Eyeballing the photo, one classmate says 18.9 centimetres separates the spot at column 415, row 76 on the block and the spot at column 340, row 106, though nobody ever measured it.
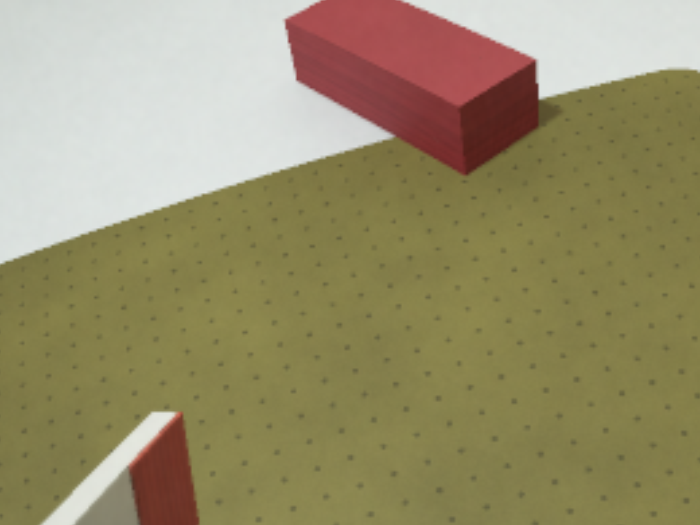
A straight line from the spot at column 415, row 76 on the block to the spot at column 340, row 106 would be 5.3 centimetres long.
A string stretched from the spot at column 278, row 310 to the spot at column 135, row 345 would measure 4.6 centimetres.
